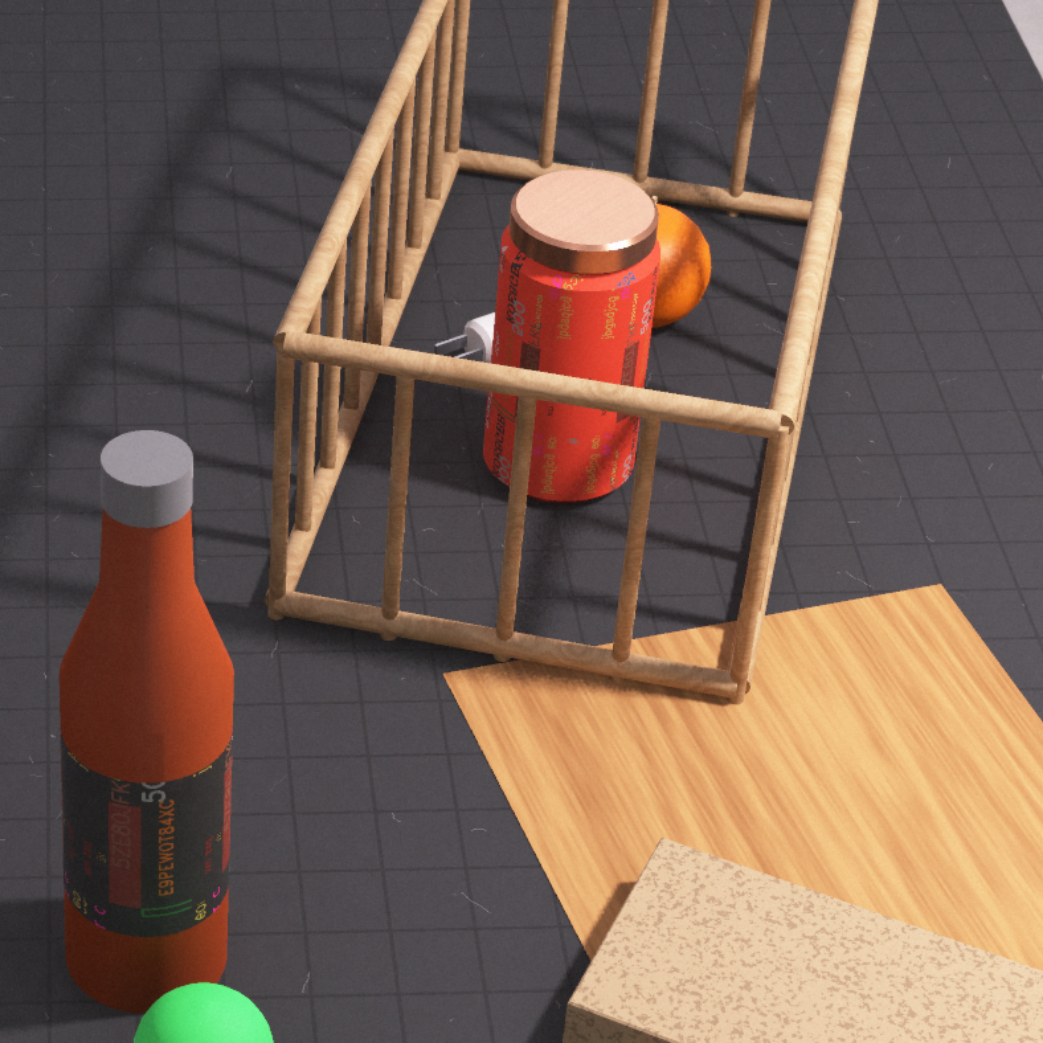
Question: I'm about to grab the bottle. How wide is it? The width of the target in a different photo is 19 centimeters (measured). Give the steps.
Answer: Distance ≈ 102.7 cm
Endpoints: (60, 722), (232, 722)
Apparent span = 232 - 60 = 172 px
Focal length ≈ 3010 px
Real span = distance * apparent span / focal length = 102.7 * 172 / 3010 = 5.9 cm
